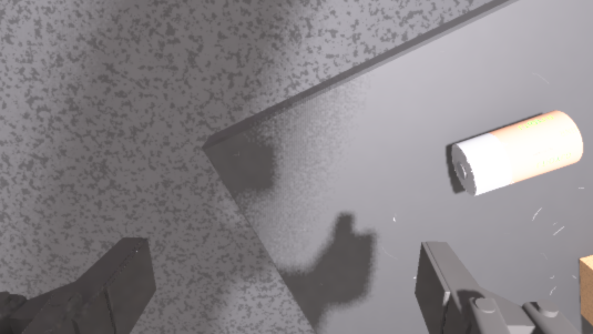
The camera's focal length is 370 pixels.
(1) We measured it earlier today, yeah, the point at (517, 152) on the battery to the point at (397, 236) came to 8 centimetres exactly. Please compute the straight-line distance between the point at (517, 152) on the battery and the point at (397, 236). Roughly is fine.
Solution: 8 centimetres
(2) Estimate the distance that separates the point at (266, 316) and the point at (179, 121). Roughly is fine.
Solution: 50 centimetres
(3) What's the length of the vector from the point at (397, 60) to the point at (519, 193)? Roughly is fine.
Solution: 11 centimetres
